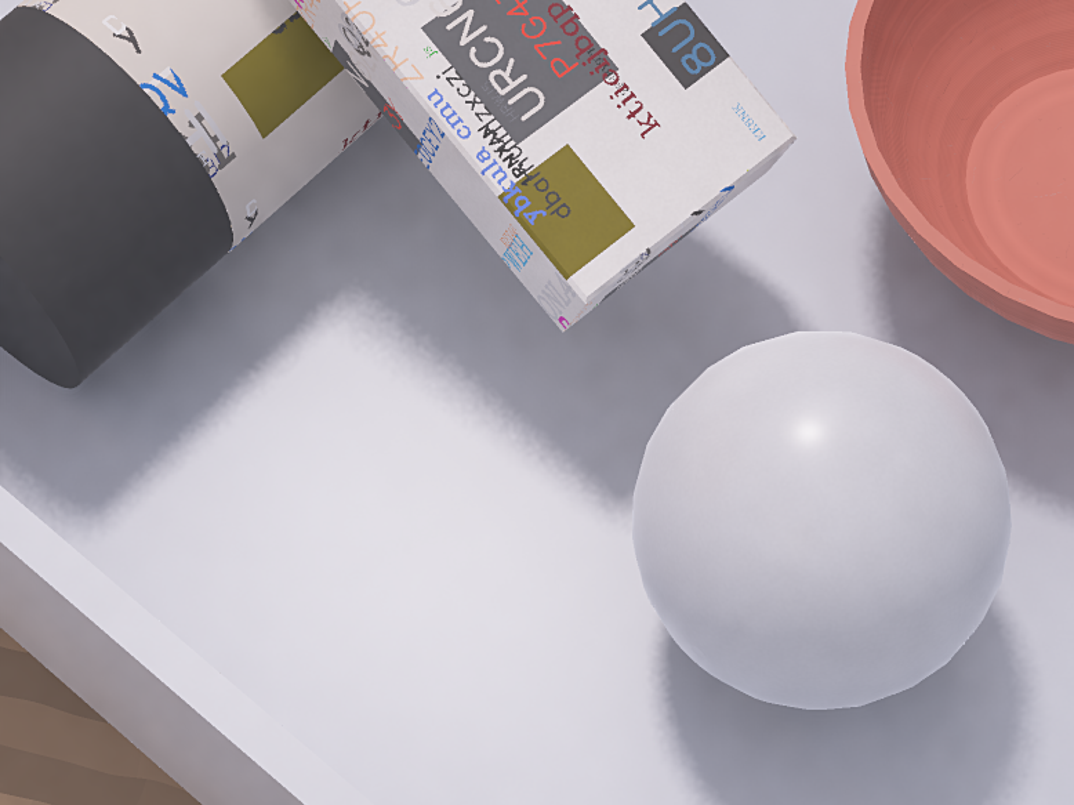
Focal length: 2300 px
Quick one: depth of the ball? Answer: 37.4 centimetres.
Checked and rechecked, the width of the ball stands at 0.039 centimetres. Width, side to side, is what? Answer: 0.039 centimetres can't be right. It looks like about 6.5 centimetres.
